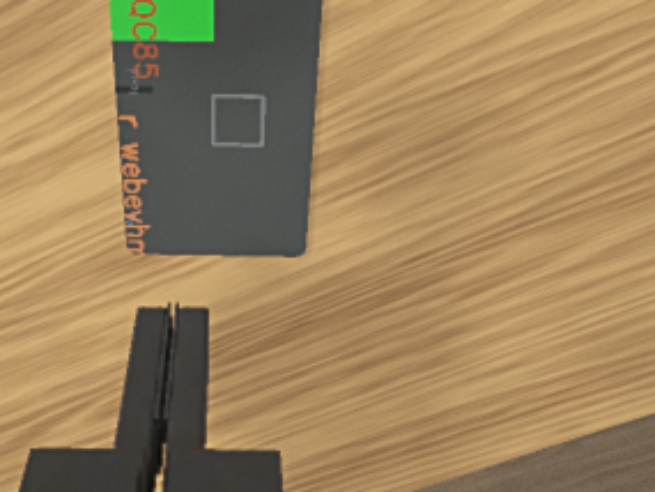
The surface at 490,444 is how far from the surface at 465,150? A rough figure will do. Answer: Around 5 inches.
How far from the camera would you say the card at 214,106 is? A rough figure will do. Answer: Around 7 inches.
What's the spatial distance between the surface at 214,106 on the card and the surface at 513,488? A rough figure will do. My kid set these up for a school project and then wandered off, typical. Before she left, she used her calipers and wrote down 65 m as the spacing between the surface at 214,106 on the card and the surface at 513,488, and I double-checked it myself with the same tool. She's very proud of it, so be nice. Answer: About 65 inches, going by the photo. Is 65 m a typo?
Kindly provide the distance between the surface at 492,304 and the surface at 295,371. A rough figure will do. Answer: Around 3 inches.
